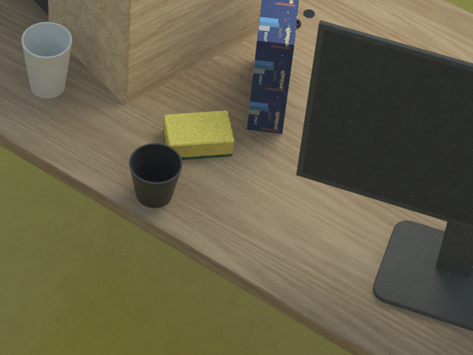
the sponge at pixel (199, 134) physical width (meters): 0.08
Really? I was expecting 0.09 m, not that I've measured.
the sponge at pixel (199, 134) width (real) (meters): 0.08
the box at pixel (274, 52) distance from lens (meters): 2.71
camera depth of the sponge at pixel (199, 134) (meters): 2.79
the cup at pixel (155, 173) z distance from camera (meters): 2.76
